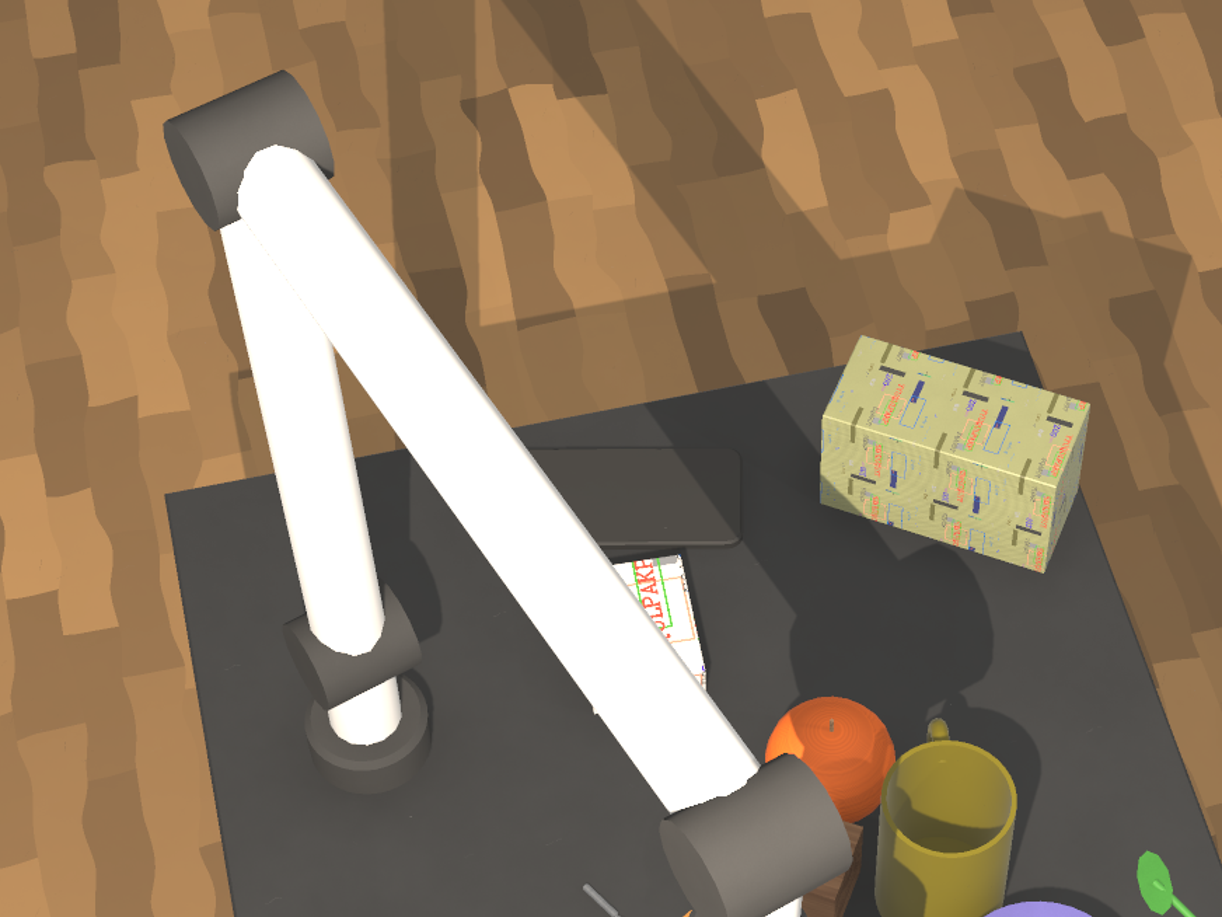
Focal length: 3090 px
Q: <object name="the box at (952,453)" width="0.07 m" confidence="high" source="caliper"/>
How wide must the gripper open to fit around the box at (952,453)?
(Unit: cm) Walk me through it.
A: Actual size ≈ 7.0 cm, as given
So the width is 7.0 cm.
